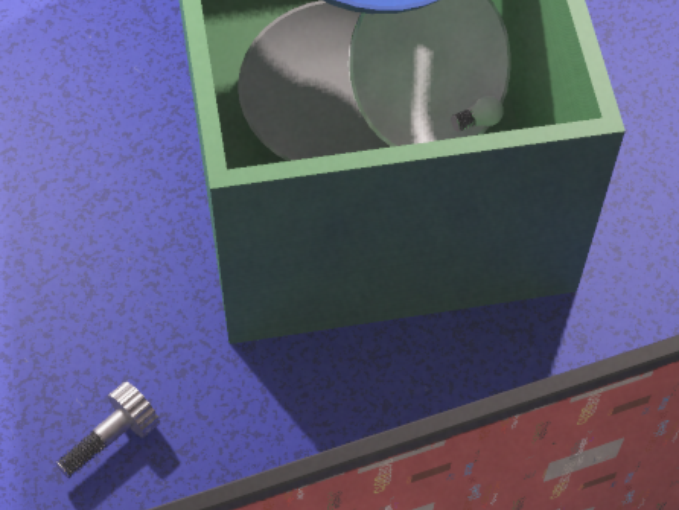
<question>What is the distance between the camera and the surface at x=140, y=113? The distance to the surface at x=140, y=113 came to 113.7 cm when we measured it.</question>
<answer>113.7 cm, going by the figure you gave.</answer>
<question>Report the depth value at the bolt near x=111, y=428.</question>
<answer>The depth is 99.6 cm.</answer>
